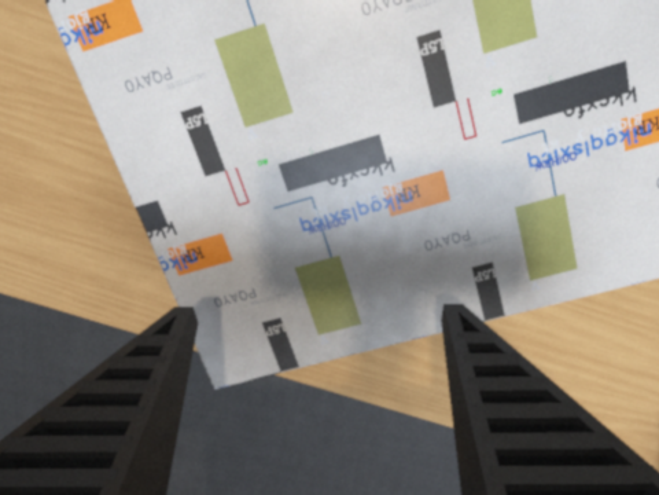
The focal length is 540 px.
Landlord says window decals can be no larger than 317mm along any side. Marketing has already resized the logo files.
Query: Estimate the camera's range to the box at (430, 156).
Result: Approx. 151mm.
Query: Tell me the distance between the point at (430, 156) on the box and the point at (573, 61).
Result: Approx. 45mm.
